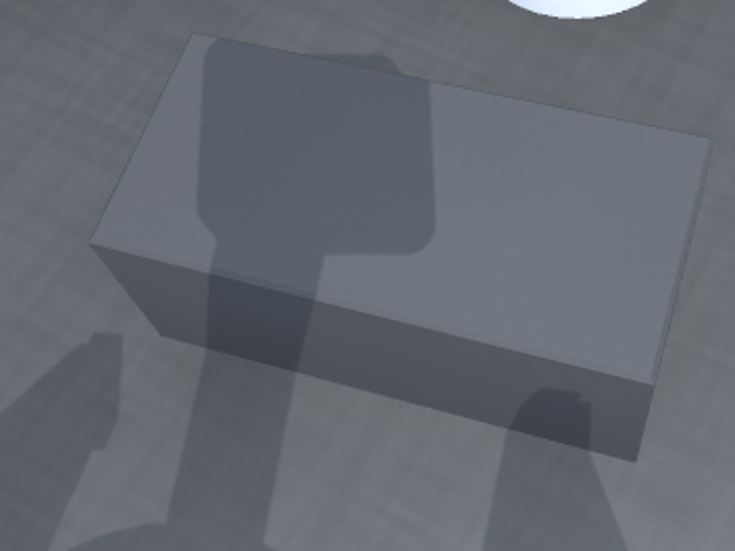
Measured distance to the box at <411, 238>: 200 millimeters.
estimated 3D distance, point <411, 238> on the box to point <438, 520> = 60 millimeters
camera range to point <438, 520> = 222 millimeters
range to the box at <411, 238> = 200 millimeters
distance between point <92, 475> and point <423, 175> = 96 millimeters
